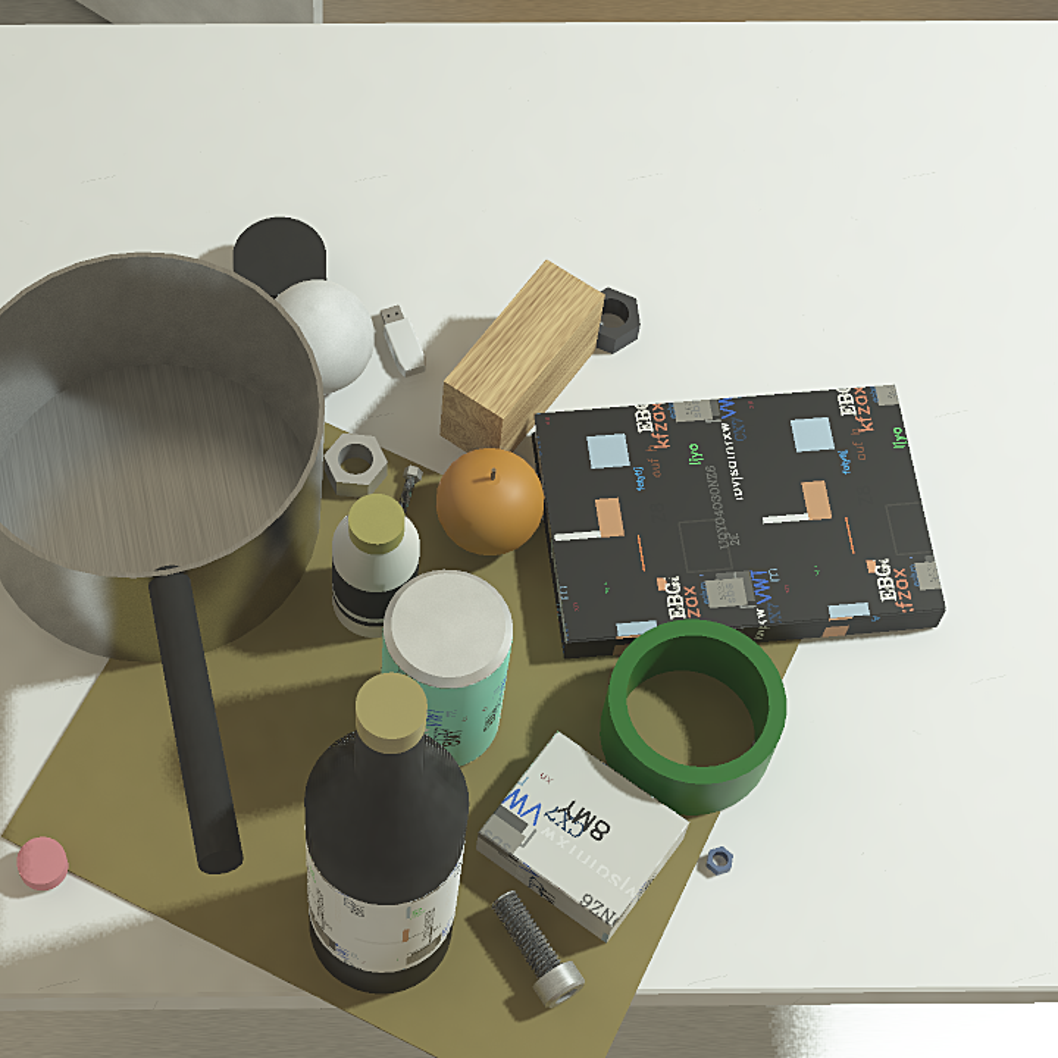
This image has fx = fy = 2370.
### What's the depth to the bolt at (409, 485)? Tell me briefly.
Roughly 136.8 cm.

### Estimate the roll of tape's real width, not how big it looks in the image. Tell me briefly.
Something like 9.4 cm.

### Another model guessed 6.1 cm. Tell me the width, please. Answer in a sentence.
My estimate is 9.4 cm.

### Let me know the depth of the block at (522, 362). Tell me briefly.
About 134.4 cm.

